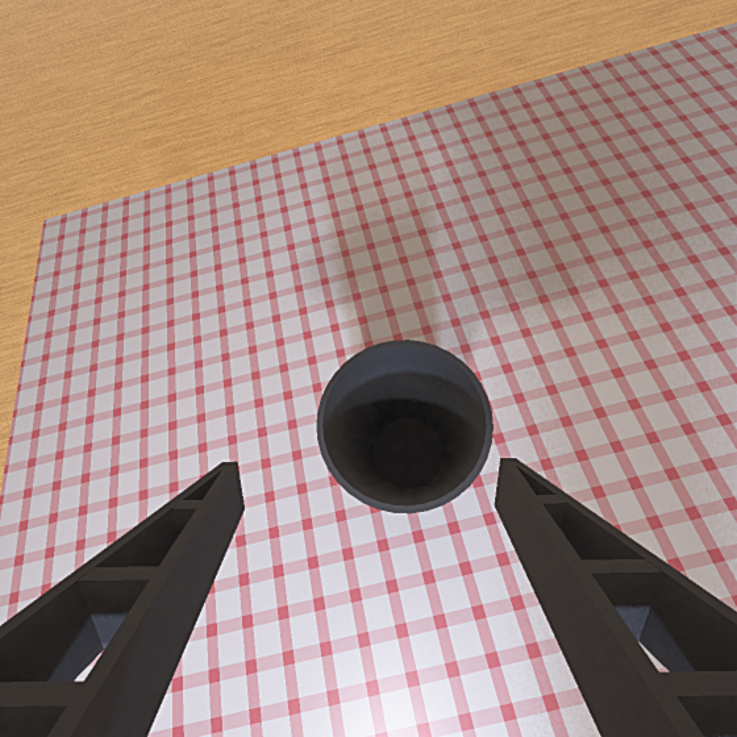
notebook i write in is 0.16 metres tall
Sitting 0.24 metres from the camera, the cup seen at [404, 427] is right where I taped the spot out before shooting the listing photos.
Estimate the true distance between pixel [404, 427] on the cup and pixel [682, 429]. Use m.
0.17

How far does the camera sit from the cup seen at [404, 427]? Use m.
0.24

